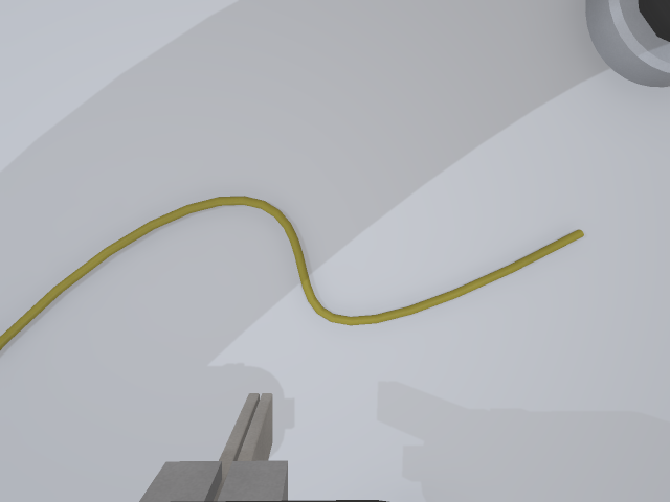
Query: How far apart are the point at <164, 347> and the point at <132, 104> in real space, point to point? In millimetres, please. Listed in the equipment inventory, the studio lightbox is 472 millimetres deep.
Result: 137
